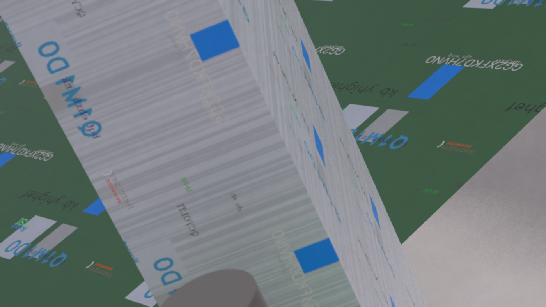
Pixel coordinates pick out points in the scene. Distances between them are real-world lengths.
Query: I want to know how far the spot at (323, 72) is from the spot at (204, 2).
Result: It's about 21.3 centimeters.
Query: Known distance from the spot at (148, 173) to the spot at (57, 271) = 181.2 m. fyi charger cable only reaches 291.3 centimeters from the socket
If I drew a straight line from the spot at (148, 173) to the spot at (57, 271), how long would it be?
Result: Roughly 181.2 centimeters. The 181.2 m figure must have the wrong number or unit.
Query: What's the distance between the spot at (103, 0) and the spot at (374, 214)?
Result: Around 22.5 centimeters, point to point.
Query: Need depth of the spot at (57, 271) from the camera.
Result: I'd say 220.1 centimeters.
